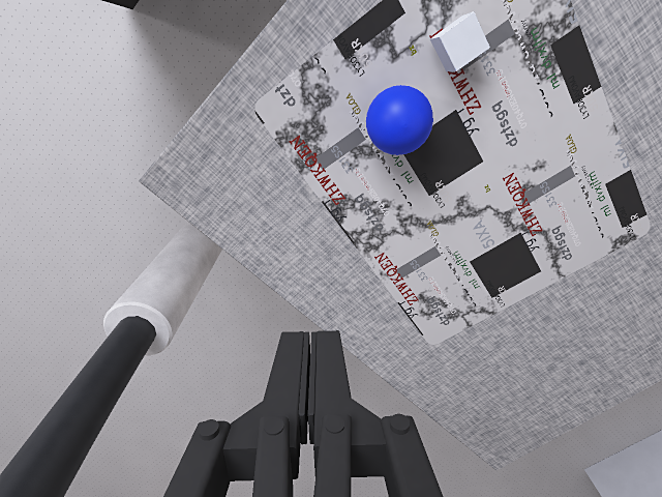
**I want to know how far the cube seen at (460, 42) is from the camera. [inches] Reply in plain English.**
I'd say 13.8 in.

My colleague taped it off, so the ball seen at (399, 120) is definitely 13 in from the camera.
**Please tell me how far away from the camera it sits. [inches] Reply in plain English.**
The depth is 13 in.

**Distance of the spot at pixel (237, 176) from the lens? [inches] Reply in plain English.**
That's 16.3 in.

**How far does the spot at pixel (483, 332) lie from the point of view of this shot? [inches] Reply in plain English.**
It's 20.1 in away.

